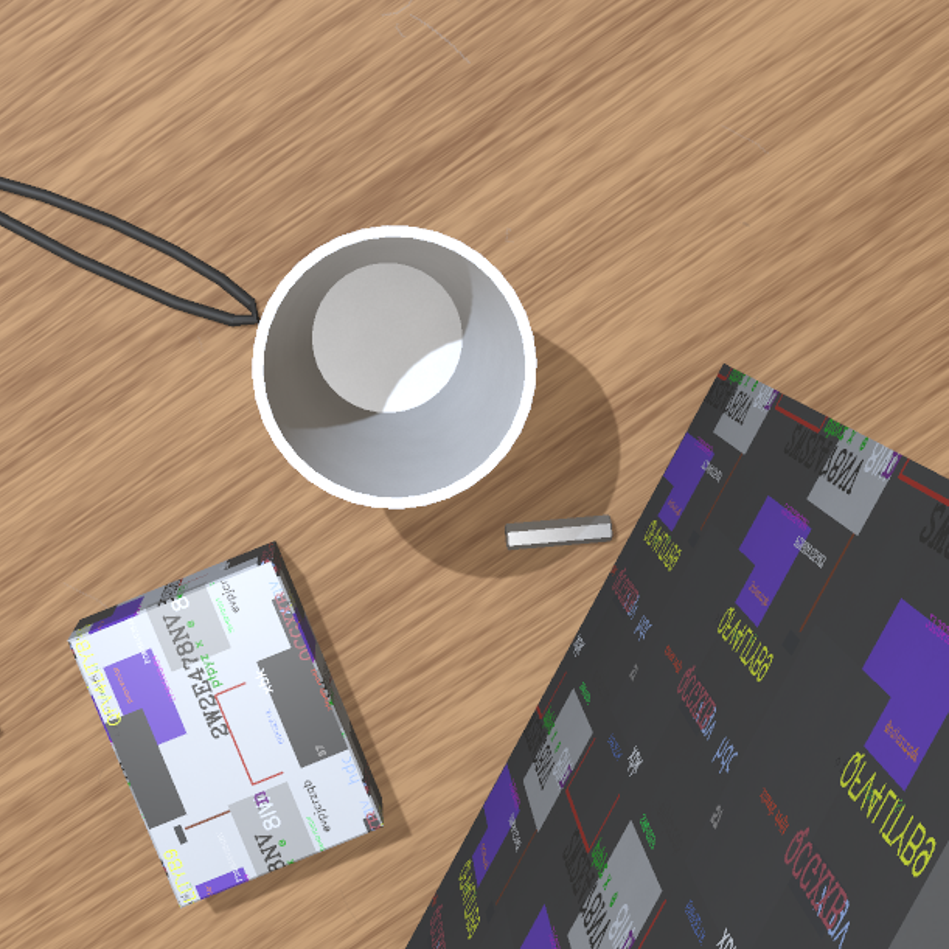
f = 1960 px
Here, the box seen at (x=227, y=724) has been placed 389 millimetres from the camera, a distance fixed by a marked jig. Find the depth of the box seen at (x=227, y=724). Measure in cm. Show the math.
Depth = 38.9 cm (from the question)
So the depth is 38.9 cm.
